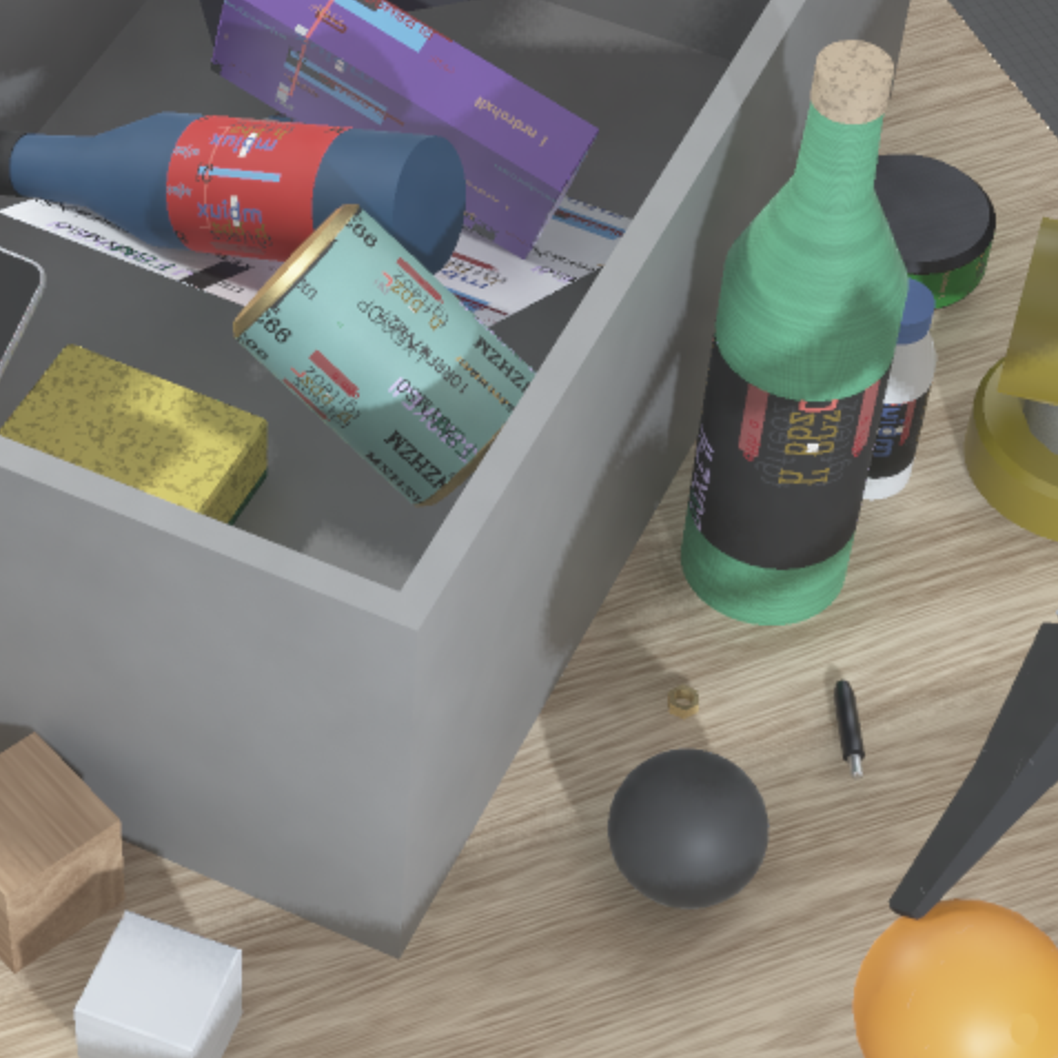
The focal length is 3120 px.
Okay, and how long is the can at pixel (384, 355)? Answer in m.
0.11m
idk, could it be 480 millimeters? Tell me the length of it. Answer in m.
0.11m
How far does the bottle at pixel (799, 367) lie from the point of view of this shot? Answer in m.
1.29m
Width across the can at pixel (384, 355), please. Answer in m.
0.07m
